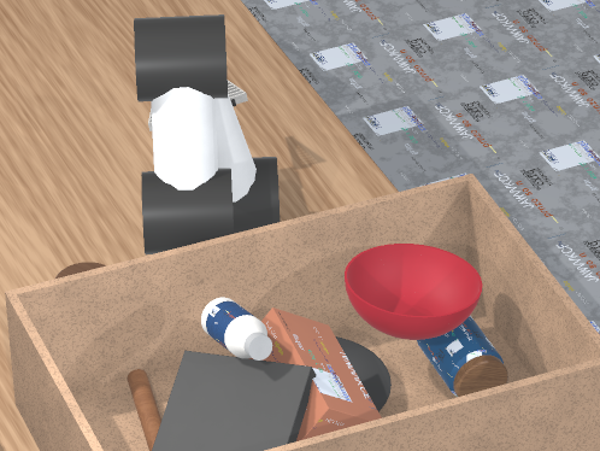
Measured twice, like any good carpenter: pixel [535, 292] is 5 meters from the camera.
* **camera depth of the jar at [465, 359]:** 5 meters
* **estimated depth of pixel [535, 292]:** 5 meters
